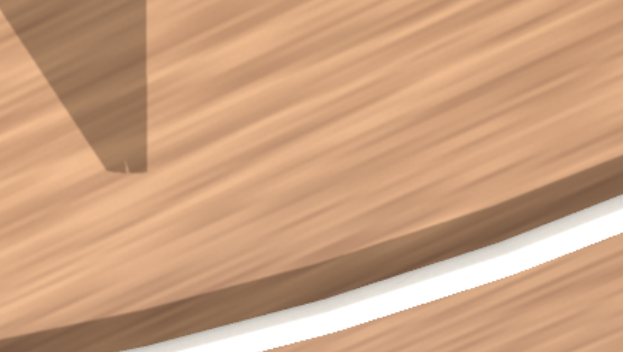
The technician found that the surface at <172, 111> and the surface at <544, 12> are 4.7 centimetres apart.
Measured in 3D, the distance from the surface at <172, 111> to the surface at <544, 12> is 4.7 centimetres.
